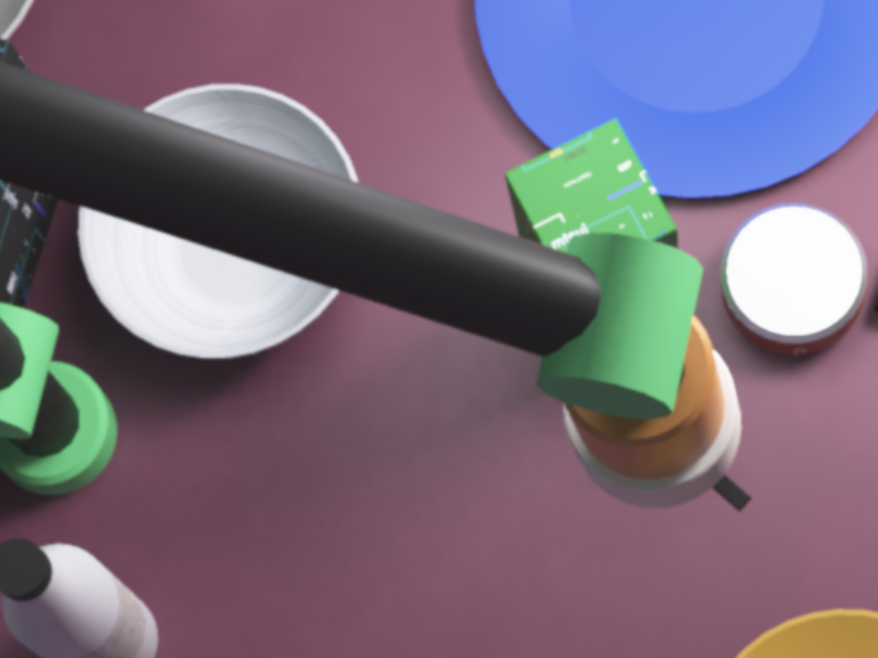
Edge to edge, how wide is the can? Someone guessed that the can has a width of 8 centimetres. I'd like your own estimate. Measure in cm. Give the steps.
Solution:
Depth: about 172.0 cm
Edges: (721, 279), (866, 279)
Span in the image = 866 - 721 = 145 px
Focal length: about 2960 px
Actual span = depth * span in the image / focal length = 172.0 * 145 / 2960 = 8.4 cm
